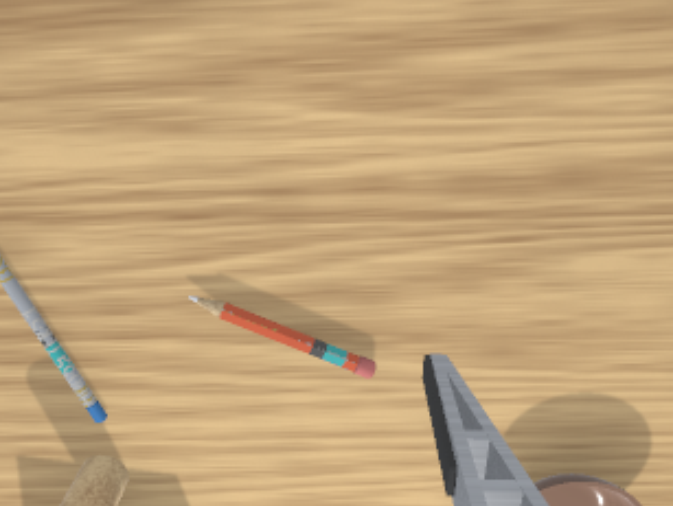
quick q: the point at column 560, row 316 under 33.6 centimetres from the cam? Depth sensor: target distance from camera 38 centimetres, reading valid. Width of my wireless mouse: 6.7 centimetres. No.
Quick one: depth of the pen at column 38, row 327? 37.5 centimetres.
